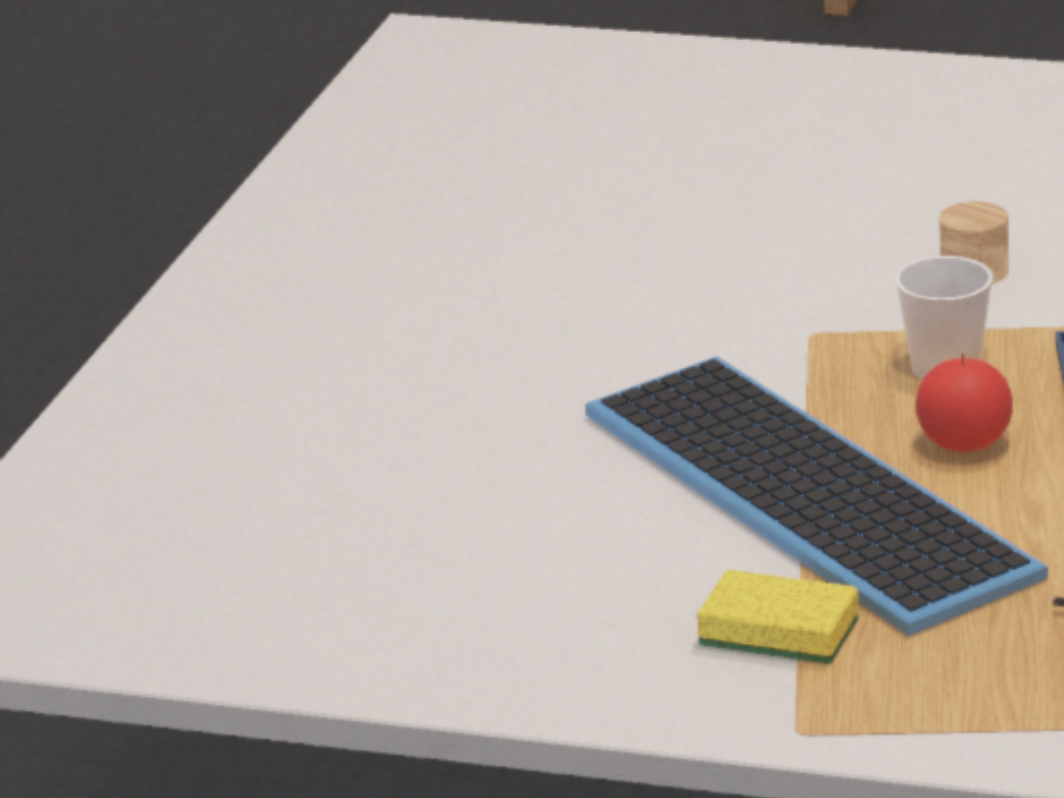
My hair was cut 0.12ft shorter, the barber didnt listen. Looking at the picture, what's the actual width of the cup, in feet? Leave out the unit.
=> 0.2
